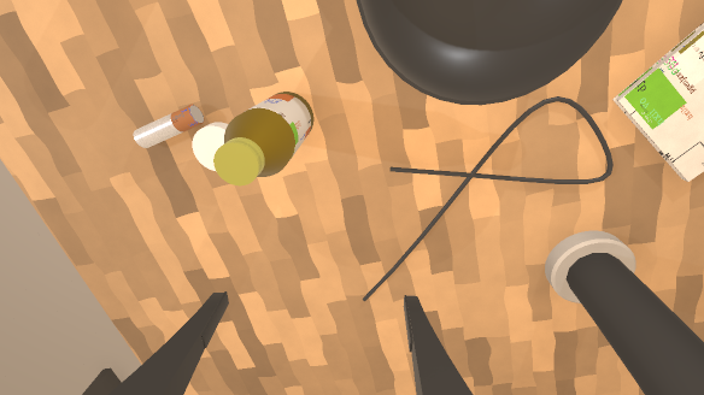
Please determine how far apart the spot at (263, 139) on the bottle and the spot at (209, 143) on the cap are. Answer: 0.143 metres
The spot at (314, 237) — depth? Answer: 0.418 metres
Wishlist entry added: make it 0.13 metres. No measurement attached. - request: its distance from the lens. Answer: 0.418 metres
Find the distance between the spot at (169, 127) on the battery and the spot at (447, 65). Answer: 0.275 metres
